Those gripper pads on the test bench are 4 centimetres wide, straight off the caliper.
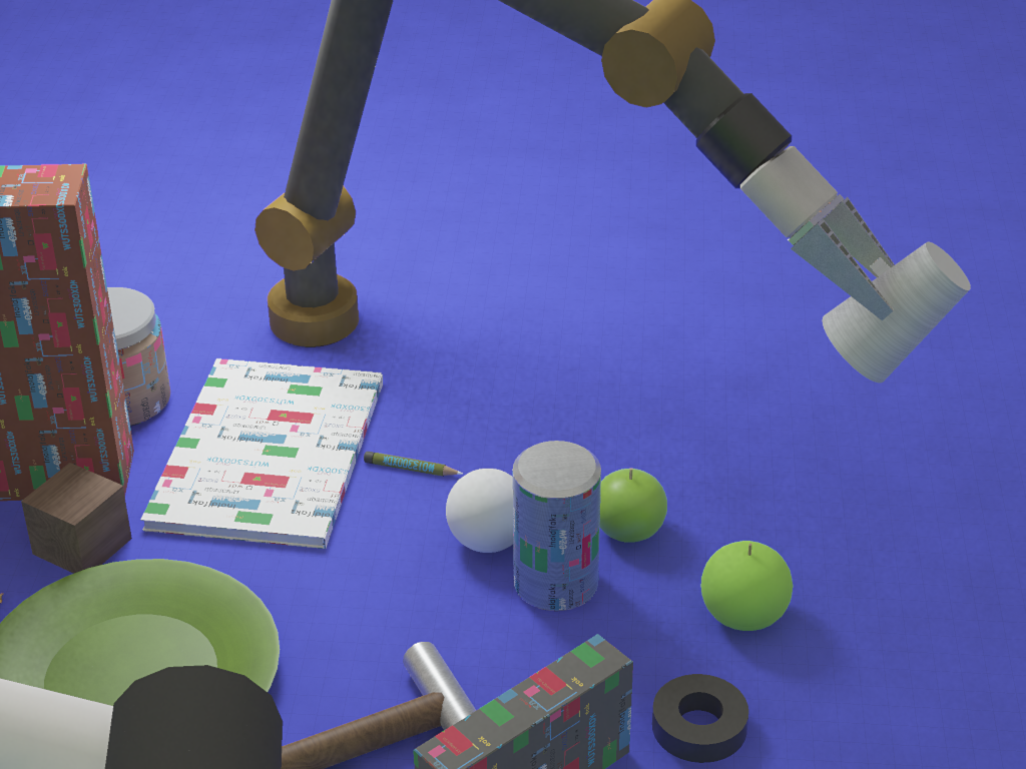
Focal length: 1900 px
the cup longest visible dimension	11 centimetres.
